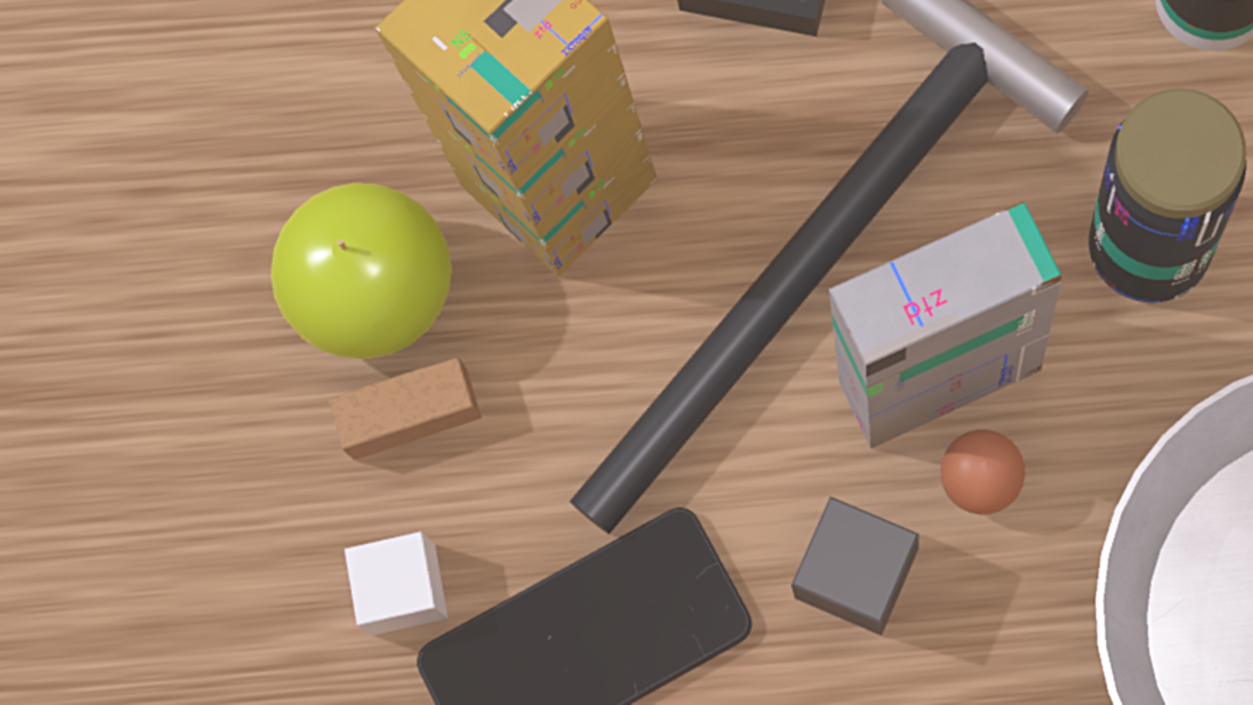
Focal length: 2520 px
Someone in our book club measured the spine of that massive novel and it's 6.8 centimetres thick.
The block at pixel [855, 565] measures 4.6 centimetres across.
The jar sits 108.5 centimetres from the camera.
